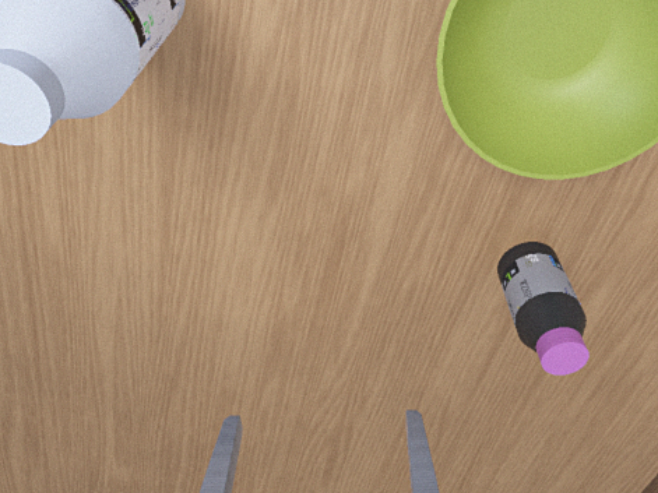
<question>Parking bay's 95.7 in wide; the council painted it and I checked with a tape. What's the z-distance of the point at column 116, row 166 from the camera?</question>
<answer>15.9 in.</answer>
